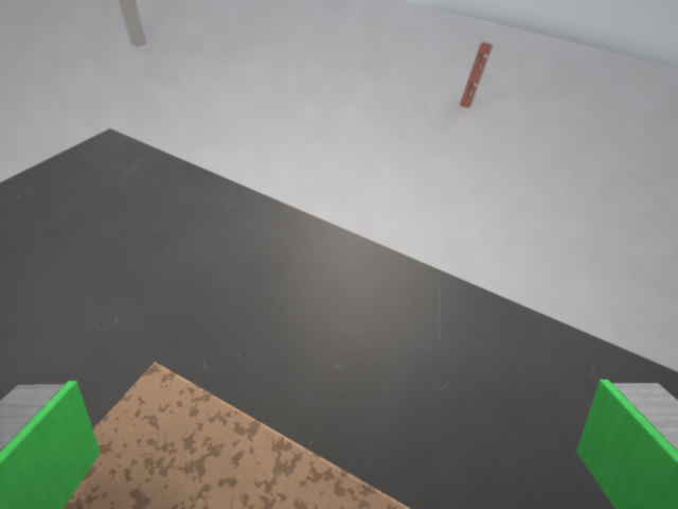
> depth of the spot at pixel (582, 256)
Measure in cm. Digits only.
153.7
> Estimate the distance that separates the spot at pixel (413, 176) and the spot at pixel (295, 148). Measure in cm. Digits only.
60.2
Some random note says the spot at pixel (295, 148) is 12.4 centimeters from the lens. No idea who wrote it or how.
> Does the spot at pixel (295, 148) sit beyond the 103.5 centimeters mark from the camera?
Yes.
